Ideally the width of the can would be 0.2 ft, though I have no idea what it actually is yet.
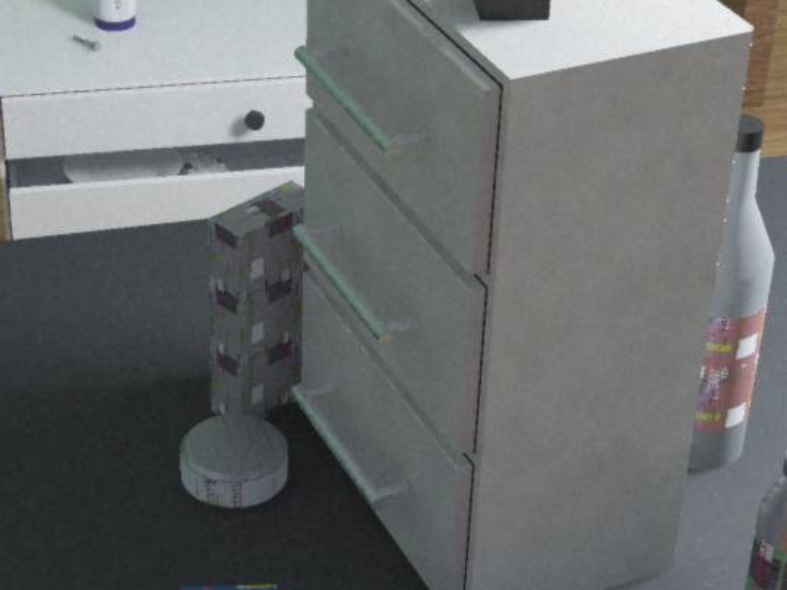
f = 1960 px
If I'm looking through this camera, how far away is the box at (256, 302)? About 5.2 ft
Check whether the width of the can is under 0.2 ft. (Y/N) N
